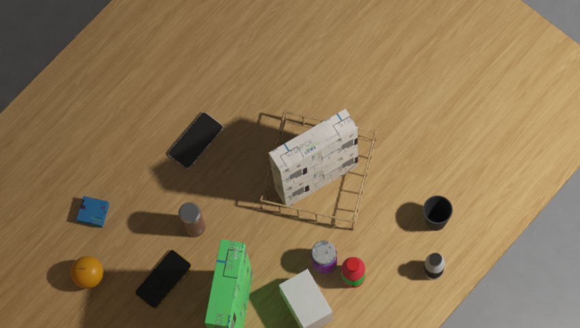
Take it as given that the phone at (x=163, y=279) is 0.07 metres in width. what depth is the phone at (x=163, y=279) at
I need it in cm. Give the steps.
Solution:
True size = 7.0 cm (as stated)
Endpoints: (152, 270), (173, 288)
Apparent size = sqrt((173 - 152)^2 + (288 - 270)^2) = 28 px
Focal length ≈ 1540 px
Depth = focal length * true size / apparent size = 1540 * 7.0 / 28 = 385.0 cm
